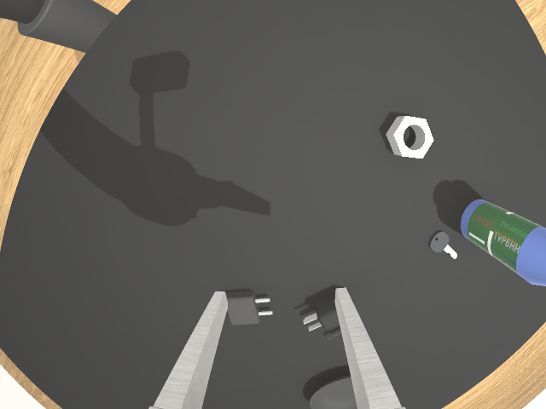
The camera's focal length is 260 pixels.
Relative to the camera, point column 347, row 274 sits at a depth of 27.8cm.
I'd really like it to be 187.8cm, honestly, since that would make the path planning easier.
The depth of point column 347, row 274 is 27.8cm.
